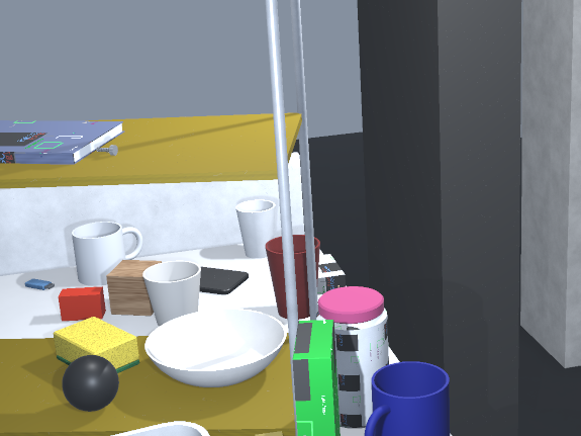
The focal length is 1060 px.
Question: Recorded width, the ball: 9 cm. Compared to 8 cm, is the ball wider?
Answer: yes

